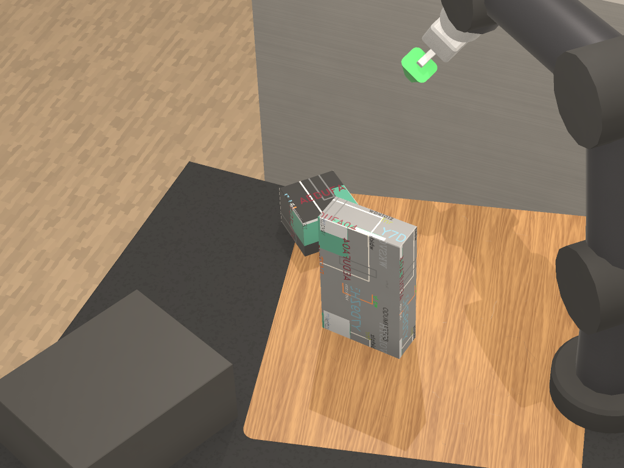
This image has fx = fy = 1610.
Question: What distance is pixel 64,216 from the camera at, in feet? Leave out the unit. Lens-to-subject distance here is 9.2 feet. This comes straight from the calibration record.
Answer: 9.2

